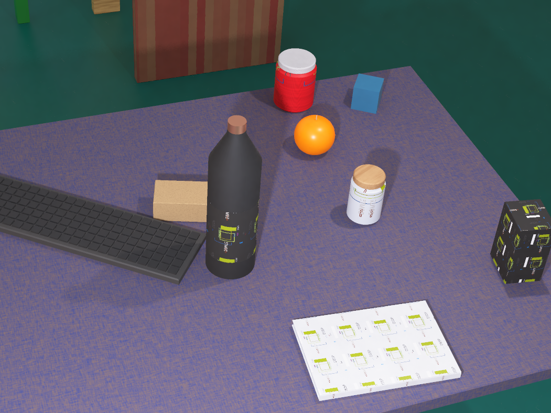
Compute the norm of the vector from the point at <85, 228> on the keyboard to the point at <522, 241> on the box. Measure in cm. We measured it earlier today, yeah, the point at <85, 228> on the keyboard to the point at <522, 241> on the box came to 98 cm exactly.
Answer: 98 cm.
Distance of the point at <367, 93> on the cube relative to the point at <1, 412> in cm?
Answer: Roughly 131 cm.
